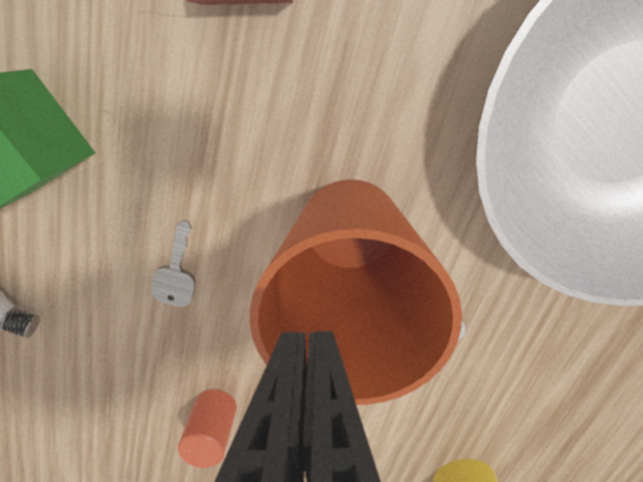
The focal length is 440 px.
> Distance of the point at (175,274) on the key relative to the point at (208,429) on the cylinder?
9.1cm
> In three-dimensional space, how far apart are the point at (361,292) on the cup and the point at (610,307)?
14.3cm
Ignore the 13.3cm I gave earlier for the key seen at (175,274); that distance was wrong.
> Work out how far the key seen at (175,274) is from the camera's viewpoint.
24.4cm
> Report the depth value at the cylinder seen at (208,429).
25.4cm
